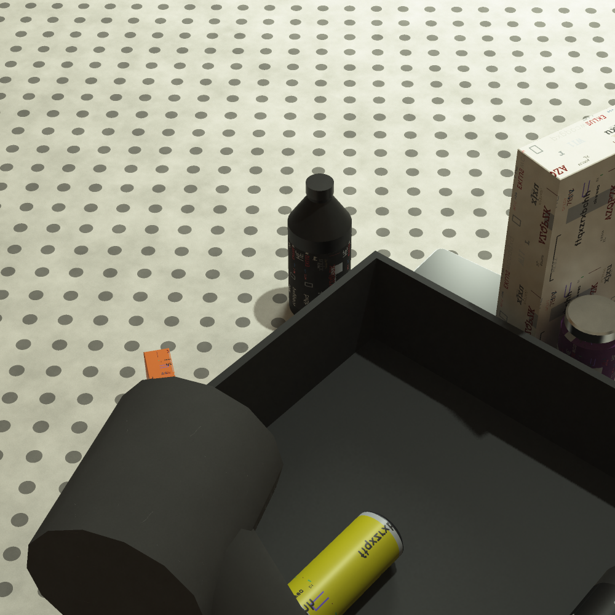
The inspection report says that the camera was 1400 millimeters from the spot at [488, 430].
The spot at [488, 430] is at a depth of 1400 millimeters.
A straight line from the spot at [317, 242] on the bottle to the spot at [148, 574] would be 833 millimeters long.
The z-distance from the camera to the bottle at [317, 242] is 1439 millimeters.
